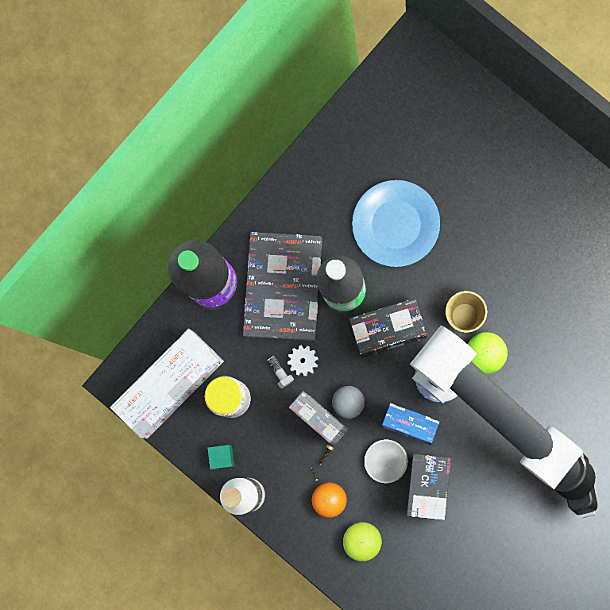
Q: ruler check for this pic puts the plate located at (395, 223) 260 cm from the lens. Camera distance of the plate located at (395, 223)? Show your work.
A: Depth = 260.0 cm (from the question)
Answer: 260.0 cm
